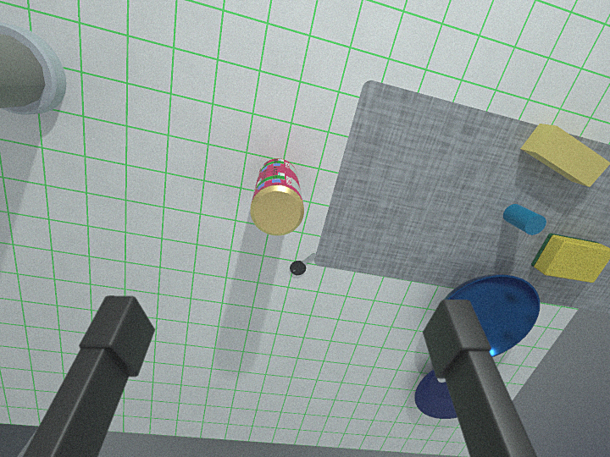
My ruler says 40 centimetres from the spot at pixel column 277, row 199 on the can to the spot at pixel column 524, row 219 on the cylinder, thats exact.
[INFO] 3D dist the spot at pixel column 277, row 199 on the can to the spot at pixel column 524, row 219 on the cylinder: 40 centimetres
